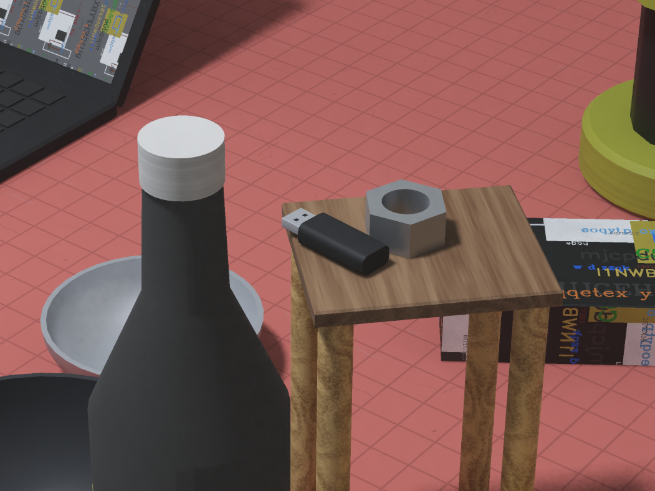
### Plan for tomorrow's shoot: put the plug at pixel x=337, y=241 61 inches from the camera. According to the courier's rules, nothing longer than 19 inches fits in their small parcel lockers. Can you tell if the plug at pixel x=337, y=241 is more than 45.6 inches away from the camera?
nope

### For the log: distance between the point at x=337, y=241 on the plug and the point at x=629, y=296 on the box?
approximately 11.6 inches

